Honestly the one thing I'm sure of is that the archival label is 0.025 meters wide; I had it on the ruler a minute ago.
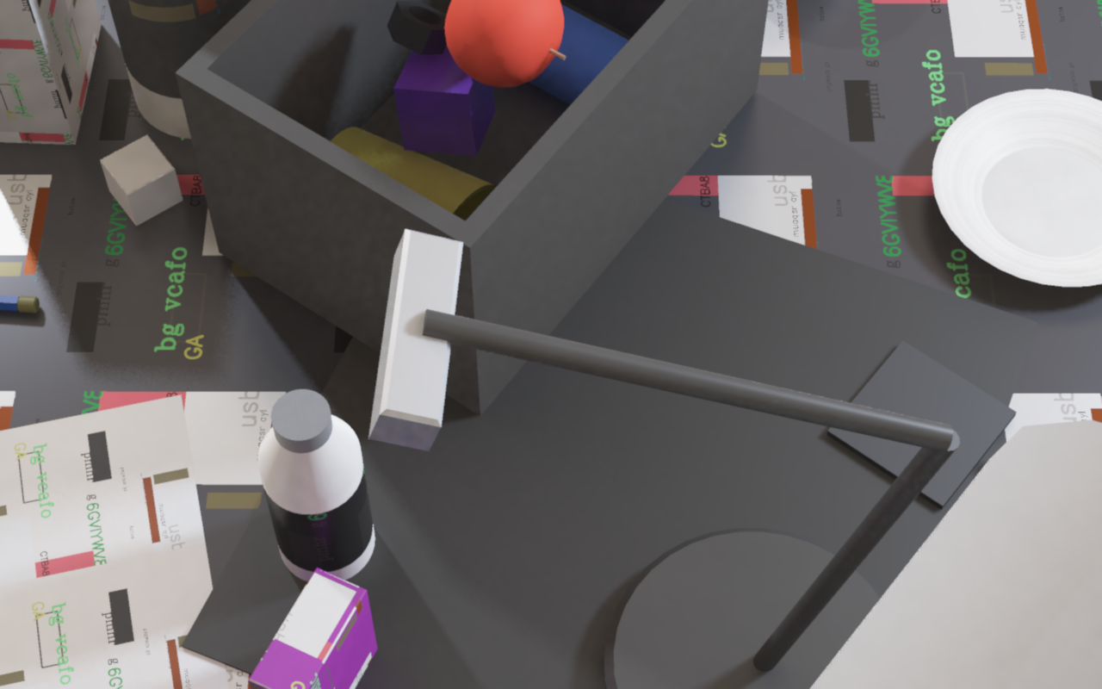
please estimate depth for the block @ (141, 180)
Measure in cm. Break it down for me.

True size ~ 3.9 cm
Opposite edges: (114, 195), (170, 164)
Size in pixels = sqrt((170 - 114)**2 + (195 - 164)**2) = 64 px
Focal length ~ 2040 px
Distance = focal length * true size / size in pixels = 2040 * 3.9 / 64 = 124.3 cm
